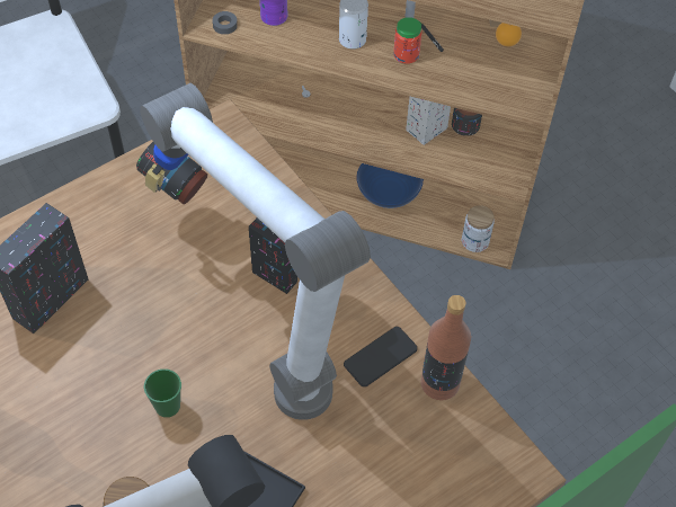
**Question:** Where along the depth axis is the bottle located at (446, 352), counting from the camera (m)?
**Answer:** around 1.98m

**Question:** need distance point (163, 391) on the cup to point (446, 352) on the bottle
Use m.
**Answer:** around 0.55m

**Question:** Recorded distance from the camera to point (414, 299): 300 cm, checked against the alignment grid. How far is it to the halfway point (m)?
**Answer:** 1.5m

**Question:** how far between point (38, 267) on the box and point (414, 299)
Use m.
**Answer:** around 1.19m

